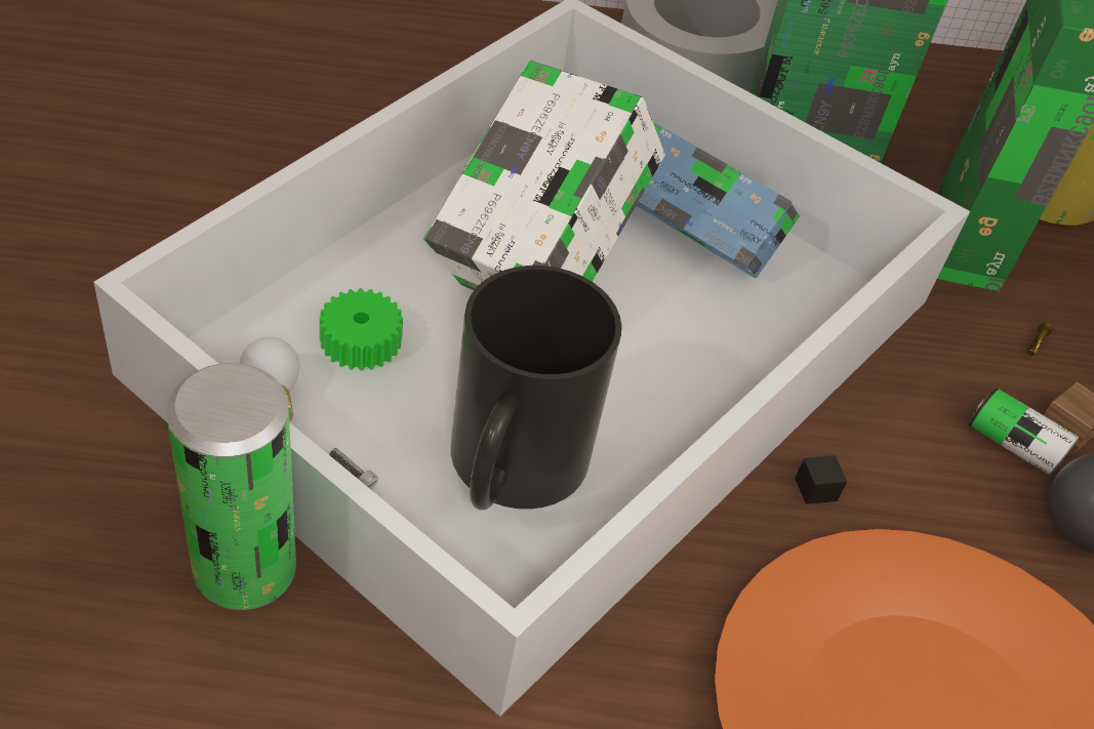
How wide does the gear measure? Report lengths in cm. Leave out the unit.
4.7

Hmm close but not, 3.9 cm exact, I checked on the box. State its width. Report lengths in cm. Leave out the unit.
3.9

